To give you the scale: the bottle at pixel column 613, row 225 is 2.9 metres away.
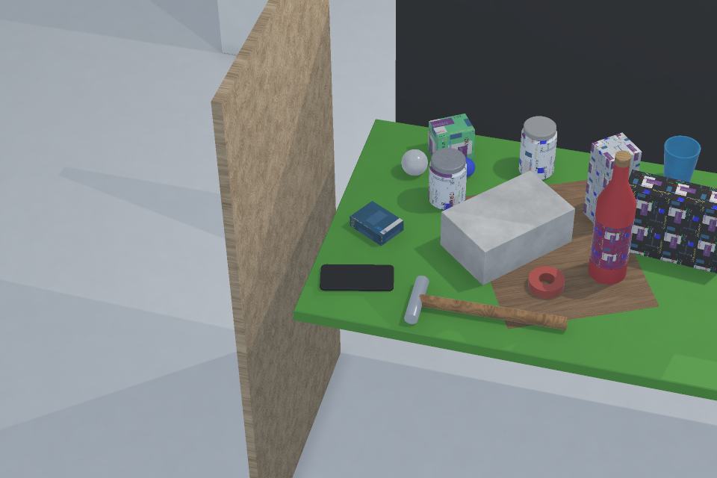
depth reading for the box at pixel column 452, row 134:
3.24 metres
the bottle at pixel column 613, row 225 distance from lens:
2.9 metres
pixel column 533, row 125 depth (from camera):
3.19 metres
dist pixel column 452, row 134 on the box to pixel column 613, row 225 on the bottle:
0.49 metres
